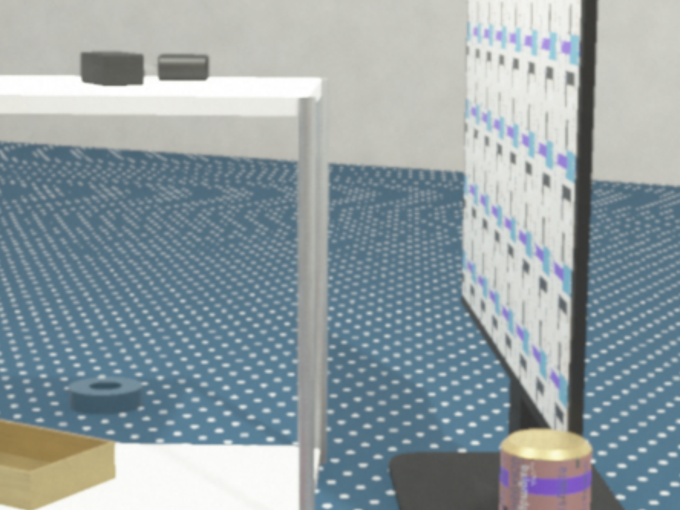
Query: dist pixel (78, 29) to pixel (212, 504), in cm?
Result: Approximately 301 cm.
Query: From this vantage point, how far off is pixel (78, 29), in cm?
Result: Depth: 403.2 cm.
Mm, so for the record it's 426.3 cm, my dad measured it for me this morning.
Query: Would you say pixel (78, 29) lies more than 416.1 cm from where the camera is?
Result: yes
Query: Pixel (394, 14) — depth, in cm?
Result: That's 379.3 cm.
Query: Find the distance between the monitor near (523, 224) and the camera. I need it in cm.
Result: That's 117.8 cm.
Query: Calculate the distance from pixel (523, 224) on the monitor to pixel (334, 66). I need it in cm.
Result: 275.5 cm
